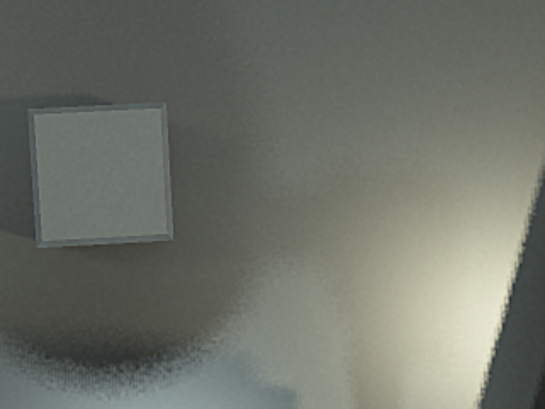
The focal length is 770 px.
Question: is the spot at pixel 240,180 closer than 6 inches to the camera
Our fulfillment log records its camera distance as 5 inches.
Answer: Yes.

